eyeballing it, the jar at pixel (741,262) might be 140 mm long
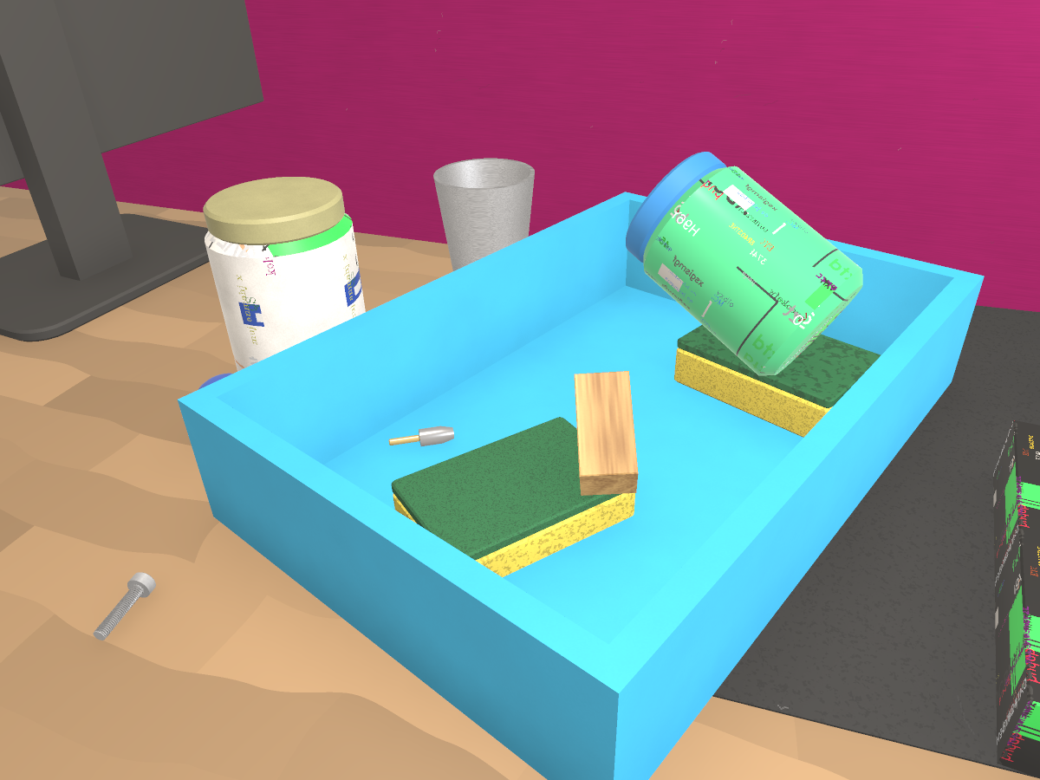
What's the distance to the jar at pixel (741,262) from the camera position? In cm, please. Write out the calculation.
Actual size ≈ 11.9 cm
Endpoints: (657, 184), (821, 332)
Apparent size = sqrt((821 - 657)^2 + (332 - 184)^2) = 221 px
Focal length ≈ 800 px
Distance from the camera = focal length * actual size / apparent size = 800 * 11.9 / 221 = 43.1 cm
